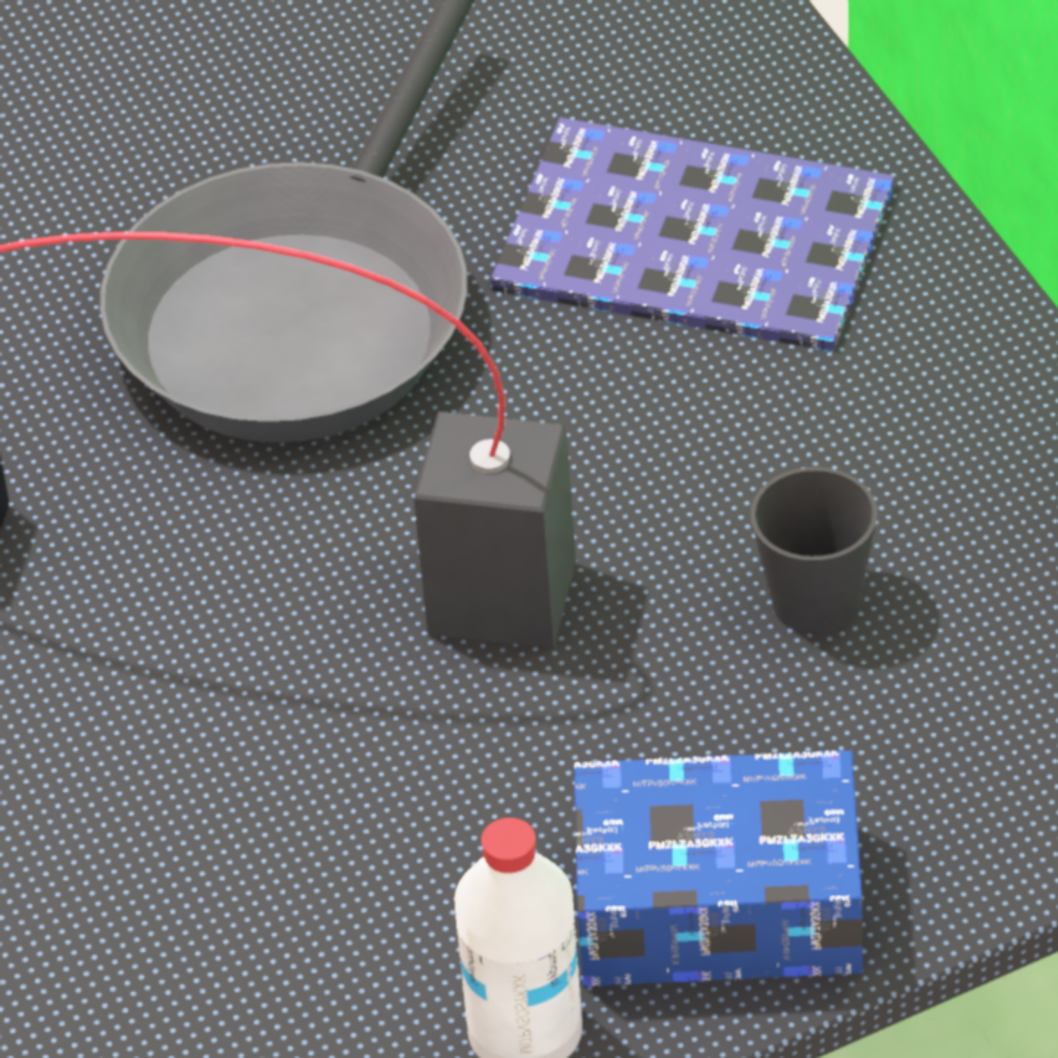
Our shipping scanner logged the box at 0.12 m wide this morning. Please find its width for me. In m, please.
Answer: 0.12 m
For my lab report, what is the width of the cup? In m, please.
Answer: 0.05 m
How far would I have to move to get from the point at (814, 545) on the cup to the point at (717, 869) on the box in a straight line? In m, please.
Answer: 0.22 m
